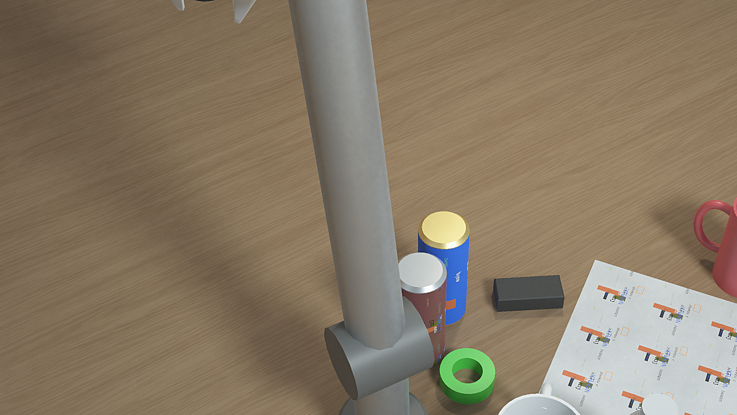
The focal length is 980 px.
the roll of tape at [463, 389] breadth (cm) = 5.6
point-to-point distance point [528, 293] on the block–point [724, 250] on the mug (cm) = 21.9
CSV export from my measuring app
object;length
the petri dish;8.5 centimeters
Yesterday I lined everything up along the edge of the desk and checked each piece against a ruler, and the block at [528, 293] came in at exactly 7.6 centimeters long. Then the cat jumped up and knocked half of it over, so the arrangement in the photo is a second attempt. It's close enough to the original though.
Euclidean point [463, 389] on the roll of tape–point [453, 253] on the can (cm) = 14.1
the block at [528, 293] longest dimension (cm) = 7.6
